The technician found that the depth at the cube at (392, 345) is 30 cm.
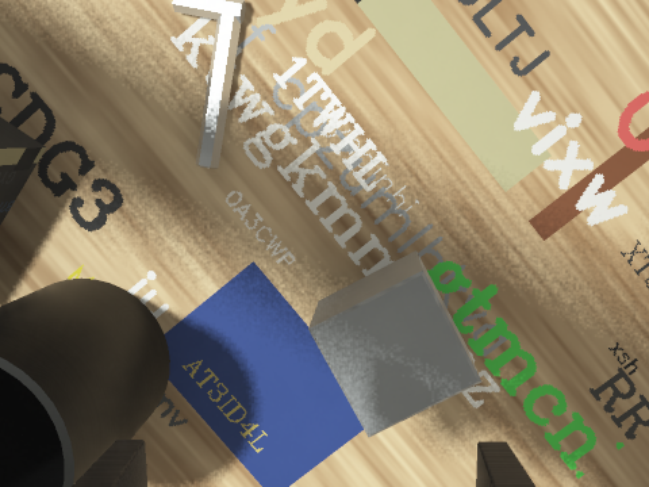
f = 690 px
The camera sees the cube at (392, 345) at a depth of 30 cm.
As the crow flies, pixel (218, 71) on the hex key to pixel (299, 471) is 21 cm.
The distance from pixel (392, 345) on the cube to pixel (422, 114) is 12 cm.
